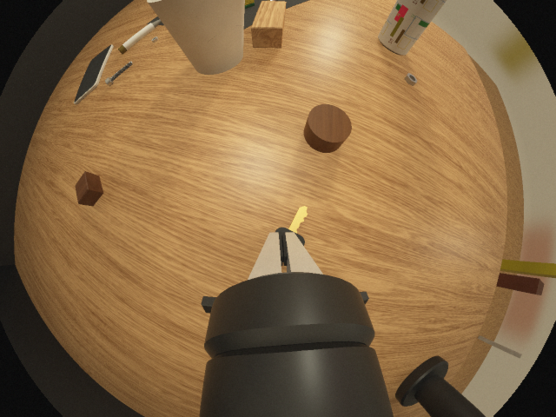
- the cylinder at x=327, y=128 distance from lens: 5.1 in
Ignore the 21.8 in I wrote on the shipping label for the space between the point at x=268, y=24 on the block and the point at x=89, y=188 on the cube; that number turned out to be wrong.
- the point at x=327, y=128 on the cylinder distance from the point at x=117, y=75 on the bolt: 12 in
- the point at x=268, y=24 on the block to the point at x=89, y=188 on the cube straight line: 10 in
